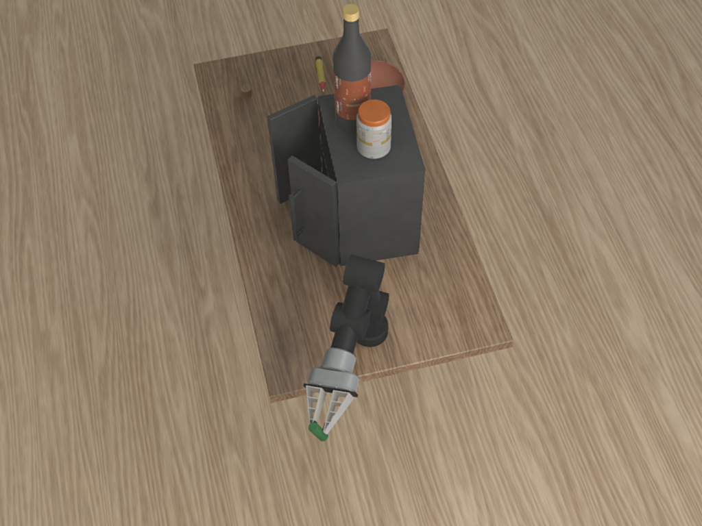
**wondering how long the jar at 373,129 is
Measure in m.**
0.12 meters

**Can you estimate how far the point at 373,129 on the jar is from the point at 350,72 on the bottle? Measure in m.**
0.12 meters

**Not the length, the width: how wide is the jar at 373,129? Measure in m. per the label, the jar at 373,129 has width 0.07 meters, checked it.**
0.07 meters

